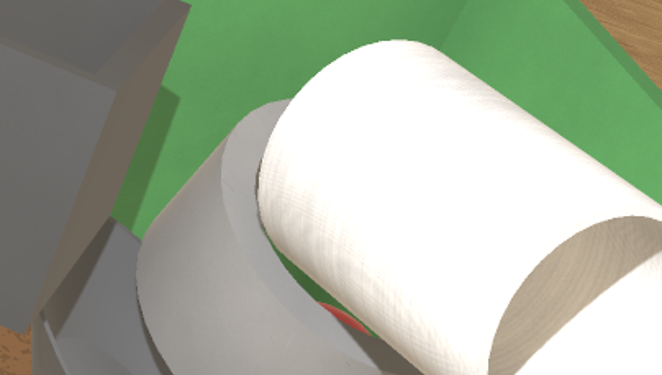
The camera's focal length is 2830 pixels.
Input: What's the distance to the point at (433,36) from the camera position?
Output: around 92.9 cm
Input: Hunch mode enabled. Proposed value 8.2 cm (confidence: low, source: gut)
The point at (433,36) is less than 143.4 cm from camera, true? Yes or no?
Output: yes
